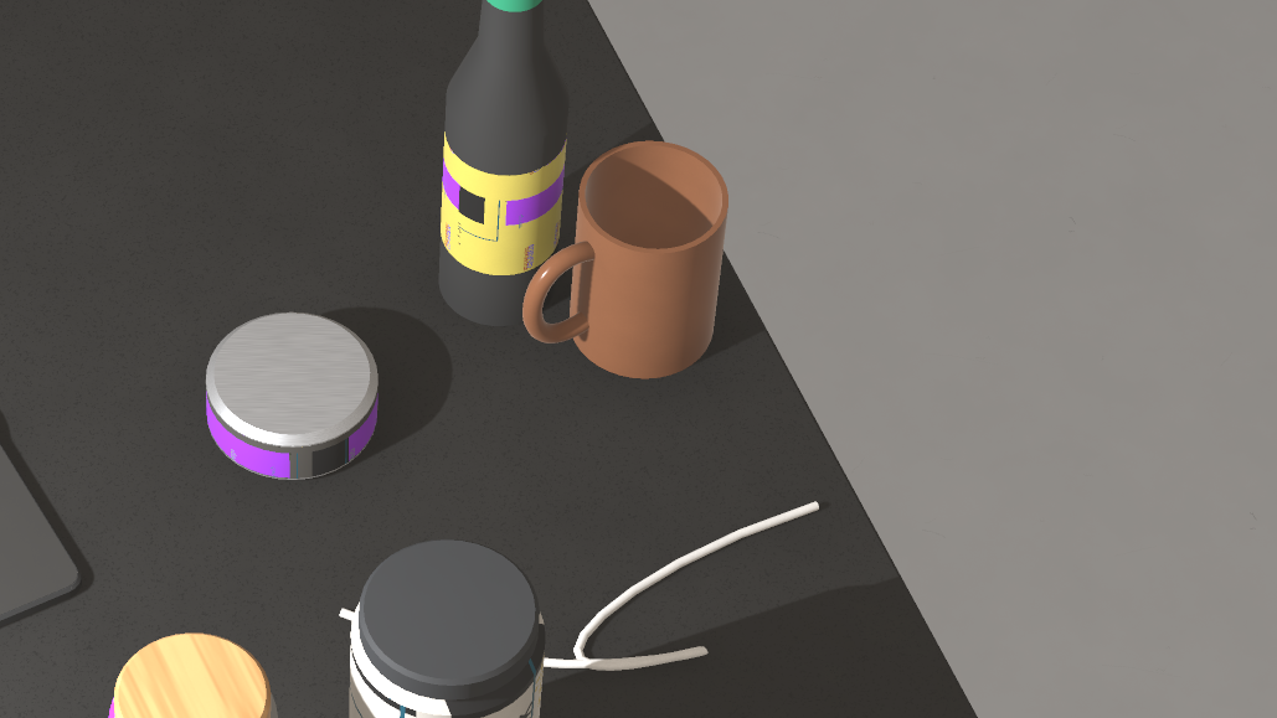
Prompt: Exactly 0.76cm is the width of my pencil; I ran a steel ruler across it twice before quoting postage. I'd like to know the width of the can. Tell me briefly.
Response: Around 8cm across.

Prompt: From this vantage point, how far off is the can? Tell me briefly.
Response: Roughly 212cm from the viewpoint.

